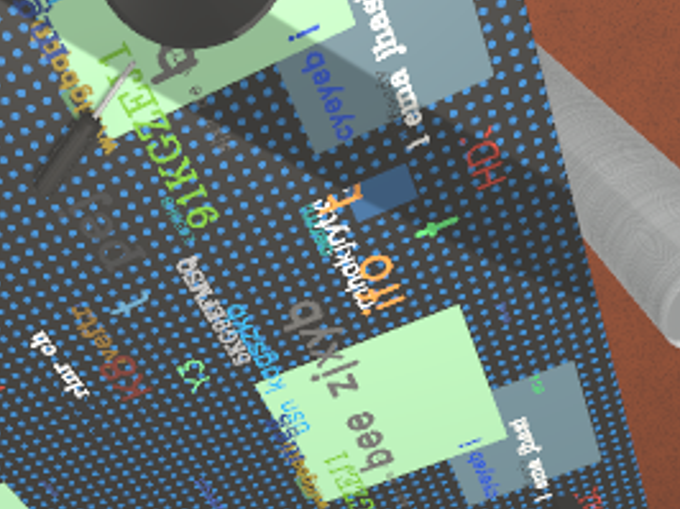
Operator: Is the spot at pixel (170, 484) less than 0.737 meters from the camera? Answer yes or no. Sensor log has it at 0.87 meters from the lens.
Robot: no
